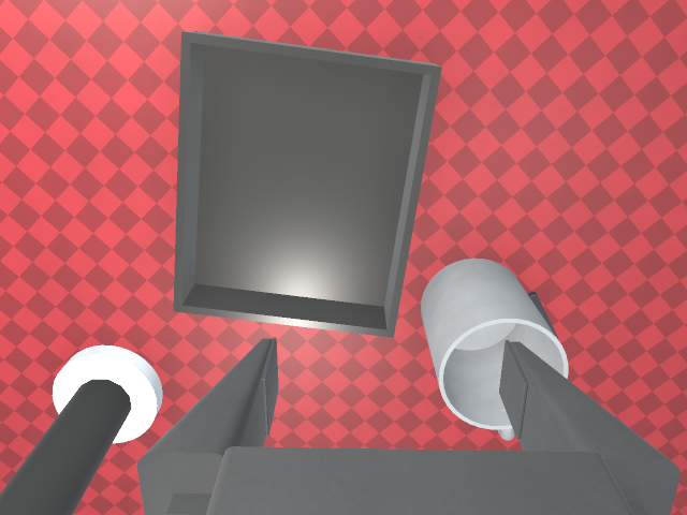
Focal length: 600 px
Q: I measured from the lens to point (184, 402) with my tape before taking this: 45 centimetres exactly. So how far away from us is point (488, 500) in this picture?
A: 7.3 centimetres
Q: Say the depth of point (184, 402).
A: 45 centimetres
